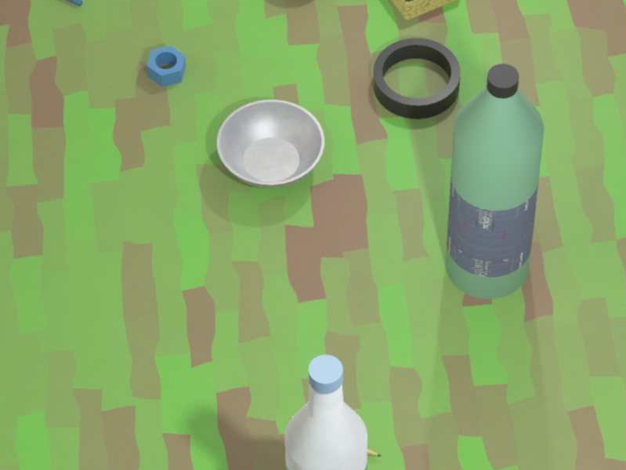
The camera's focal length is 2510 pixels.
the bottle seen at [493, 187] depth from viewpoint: 246 cm.
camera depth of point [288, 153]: 272 cm.
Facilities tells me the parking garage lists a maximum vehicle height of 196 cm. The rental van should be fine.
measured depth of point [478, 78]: 279 cm.
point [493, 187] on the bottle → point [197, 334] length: 36 cm.
